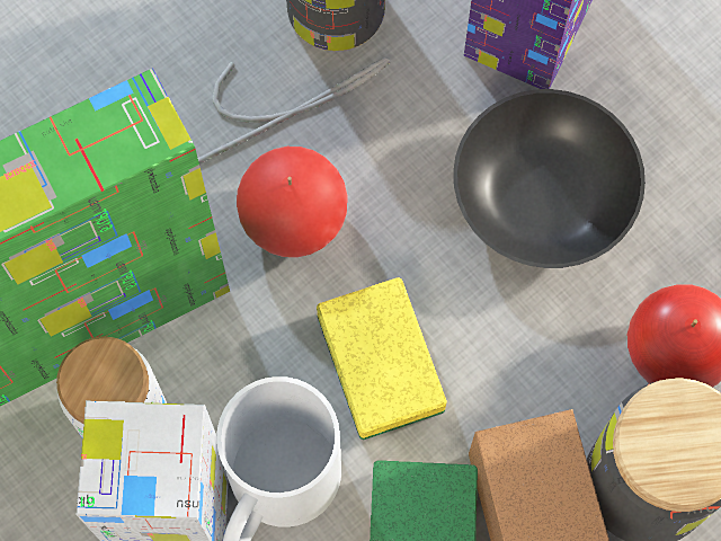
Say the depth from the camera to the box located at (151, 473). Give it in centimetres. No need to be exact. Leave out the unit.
97
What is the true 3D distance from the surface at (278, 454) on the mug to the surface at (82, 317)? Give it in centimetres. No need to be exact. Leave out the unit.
17
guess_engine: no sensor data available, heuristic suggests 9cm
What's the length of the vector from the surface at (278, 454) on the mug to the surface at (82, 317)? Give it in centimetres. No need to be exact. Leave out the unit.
17
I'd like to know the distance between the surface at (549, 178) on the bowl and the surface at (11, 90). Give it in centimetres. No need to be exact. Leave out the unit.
40
